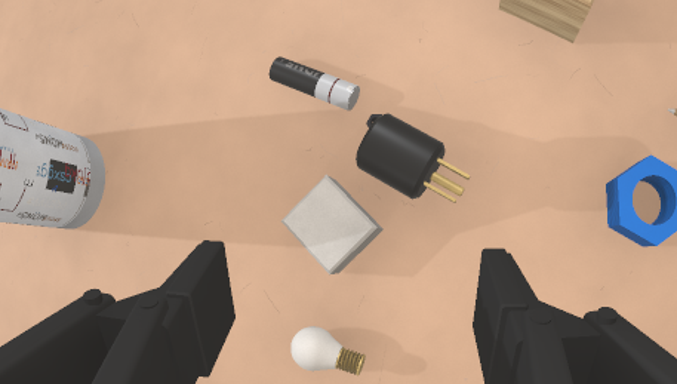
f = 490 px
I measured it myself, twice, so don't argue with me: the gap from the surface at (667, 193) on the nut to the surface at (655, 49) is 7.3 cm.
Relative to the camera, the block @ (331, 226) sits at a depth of 20.4 cm.
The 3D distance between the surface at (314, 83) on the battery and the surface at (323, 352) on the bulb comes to 11.9 cm.
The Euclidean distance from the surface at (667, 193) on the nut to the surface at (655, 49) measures 7.3 cm.
